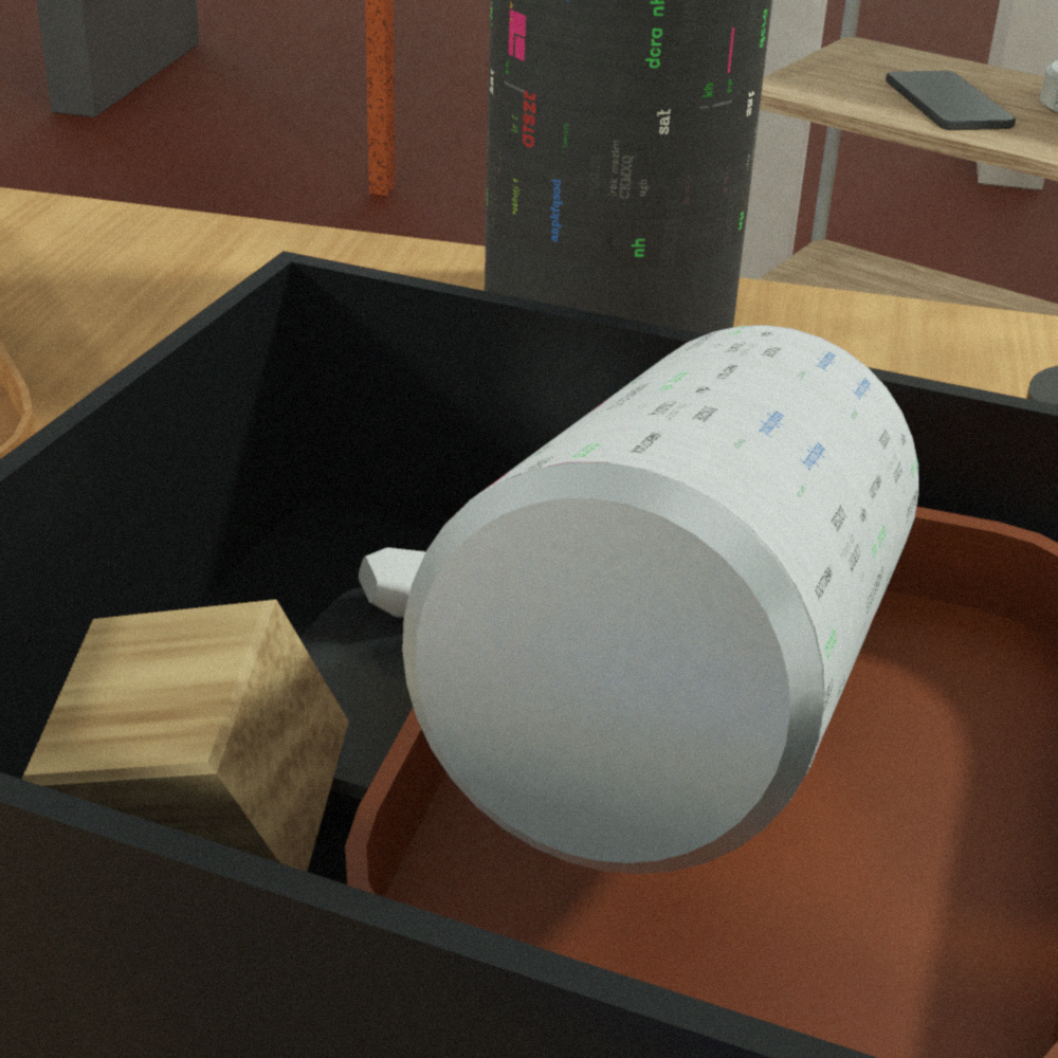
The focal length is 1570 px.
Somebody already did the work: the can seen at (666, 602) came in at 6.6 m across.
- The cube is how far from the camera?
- 27.8 centimeters
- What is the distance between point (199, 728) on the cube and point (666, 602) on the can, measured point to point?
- 9.8 centimeters
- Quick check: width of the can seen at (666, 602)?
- About 6.6 centimeters, going by the photo. Is 6.6 m a typo?
